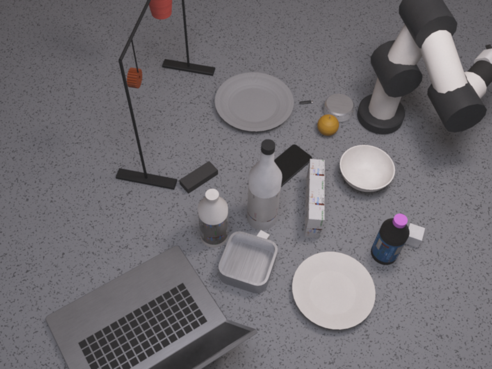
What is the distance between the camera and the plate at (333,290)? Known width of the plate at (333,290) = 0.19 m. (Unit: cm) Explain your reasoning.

Actual span ~ 19.0 cm (from the question)
Edges: (292, 290), (374, 290)
Span in the image = 374 - 292 = 82 px
Focal length ~ 560 px
Distance = focal length * actual span / span in the image = 560 * 19.0 / 82 = 129.8 cm
